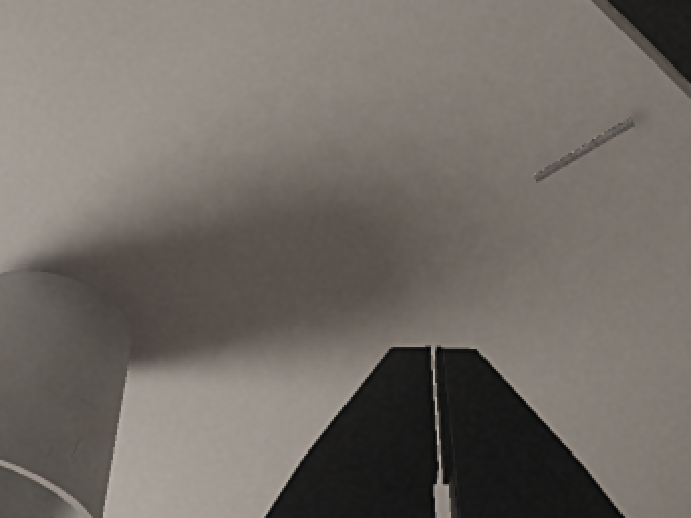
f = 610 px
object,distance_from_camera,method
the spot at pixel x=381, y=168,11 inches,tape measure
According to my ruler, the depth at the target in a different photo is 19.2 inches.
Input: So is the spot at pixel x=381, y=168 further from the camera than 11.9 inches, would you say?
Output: No.
